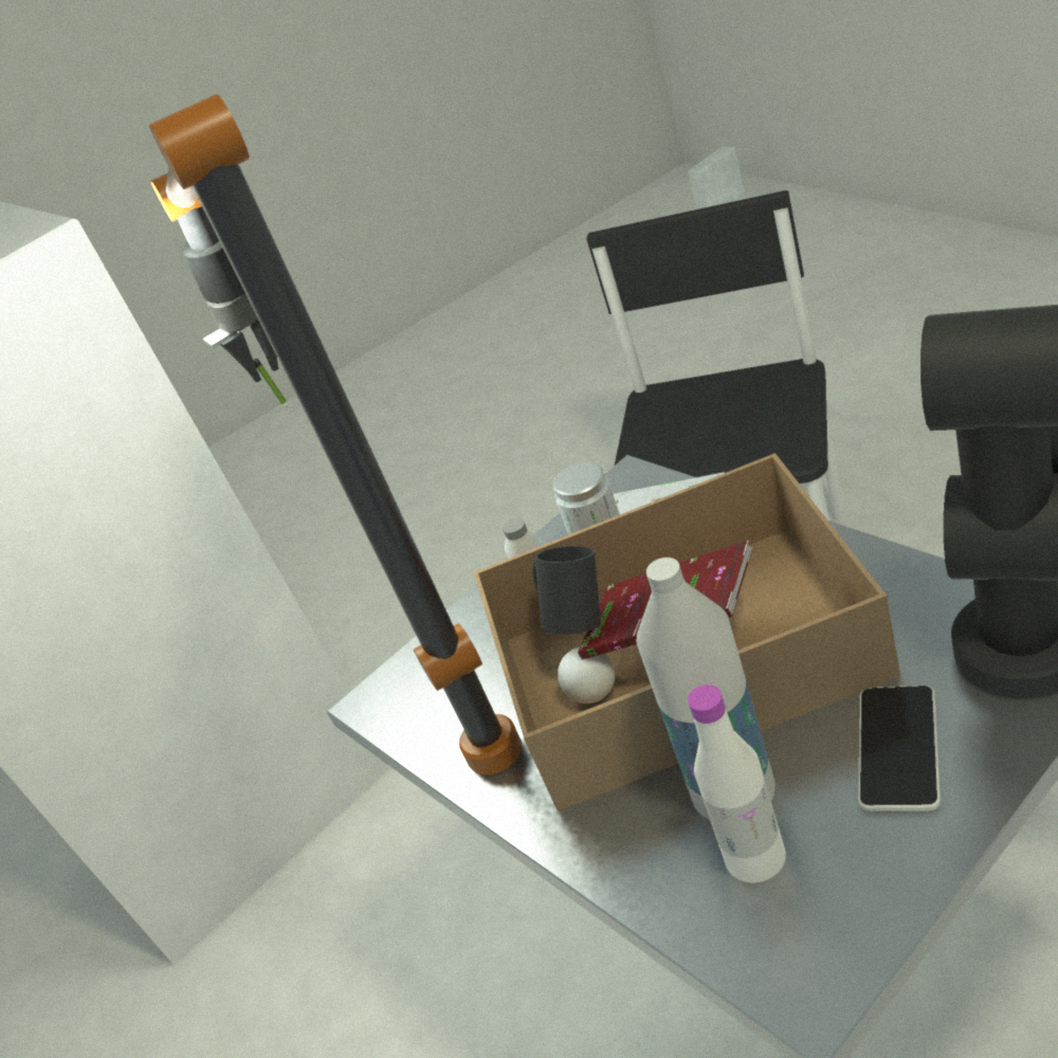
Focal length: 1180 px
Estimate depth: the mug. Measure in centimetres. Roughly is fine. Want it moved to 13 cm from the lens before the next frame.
133 cm.

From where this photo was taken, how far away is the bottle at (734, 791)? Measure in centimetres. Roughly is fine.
105 cm.

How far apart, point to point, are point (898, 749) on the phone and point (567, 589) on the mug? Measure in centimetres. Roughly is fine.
39 cm.

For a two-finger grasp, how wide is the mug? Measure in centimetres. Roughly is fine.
7 cm.

